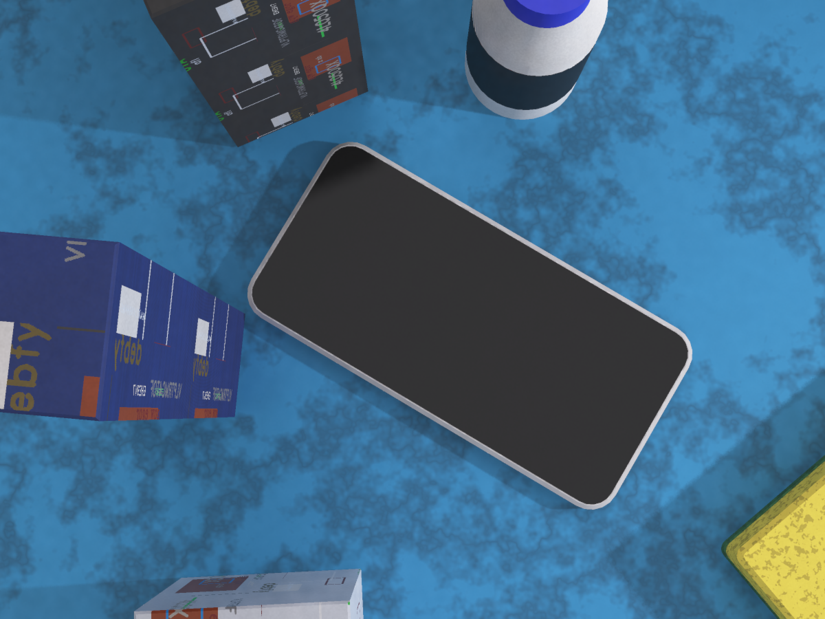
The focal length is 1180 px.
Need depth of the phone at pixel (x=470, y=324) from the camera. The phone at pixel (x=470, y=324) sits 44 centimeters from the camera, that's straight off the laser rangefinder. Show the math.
Distance ≈ 44.0 cm (as stated)
Answer: 44.0 cm
